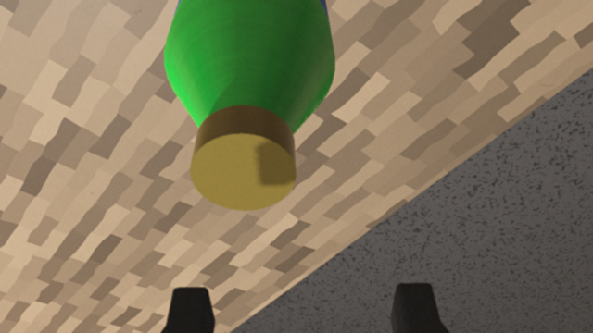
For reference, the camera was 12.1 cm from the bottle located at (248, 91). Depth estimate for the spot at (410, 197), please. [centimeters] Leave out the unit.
34.6
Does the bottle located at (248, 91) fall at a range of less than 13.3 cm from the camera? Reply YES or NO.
YES
